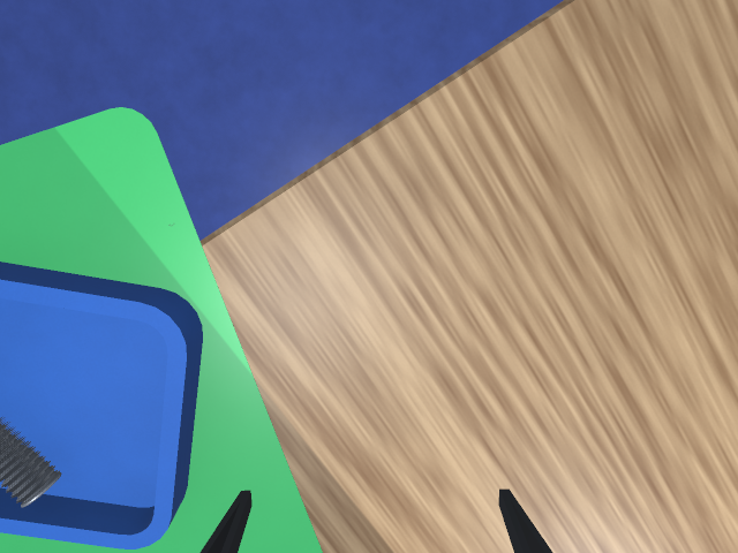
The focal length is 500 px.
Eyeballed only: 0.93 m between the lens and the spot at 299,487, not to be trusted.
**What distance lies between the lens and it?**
0.203 m

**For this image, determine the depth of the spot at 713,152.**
0.173 m

